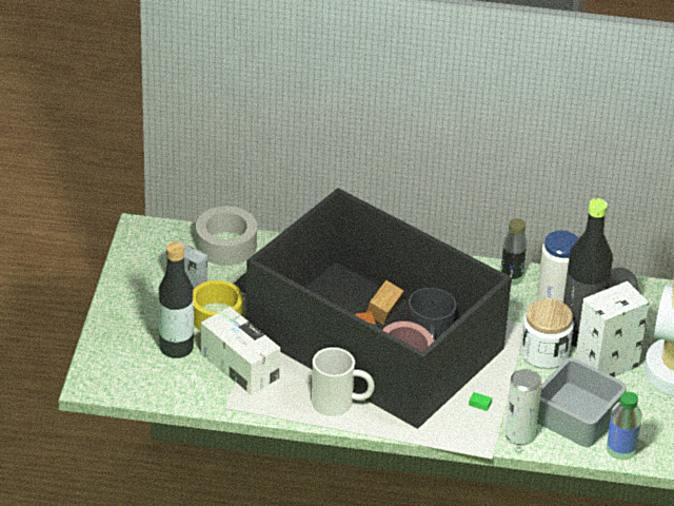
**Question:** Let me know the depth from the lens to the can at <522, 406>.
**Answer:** 4 m

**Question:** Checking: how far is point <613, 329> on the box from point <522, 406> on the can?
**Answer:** 0.2 m

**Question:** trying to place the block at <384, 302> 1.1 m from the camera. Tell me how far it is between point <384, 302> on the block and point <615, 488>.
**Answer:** 1.1 m

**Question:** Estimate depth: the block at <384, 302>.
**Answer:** 4.2 m

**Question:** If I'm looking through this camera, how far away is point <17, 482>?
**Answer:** 5.1 m

